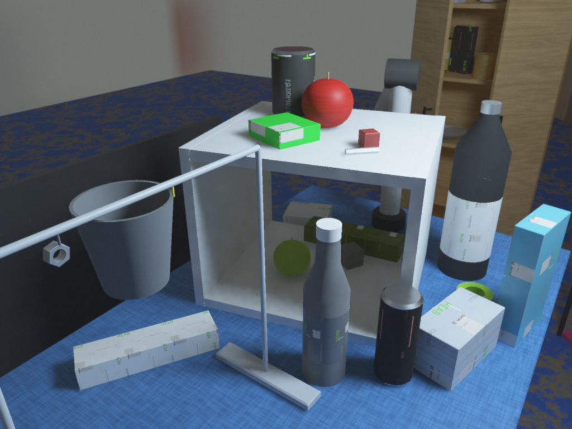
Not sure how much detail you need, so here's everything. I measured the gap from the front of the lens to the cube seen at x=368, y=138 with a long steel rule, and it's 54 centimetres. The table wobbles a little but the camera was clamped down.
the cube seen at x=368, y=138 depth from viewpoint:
54 centimetres
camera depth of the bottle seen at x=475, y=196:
63.9 centimetres
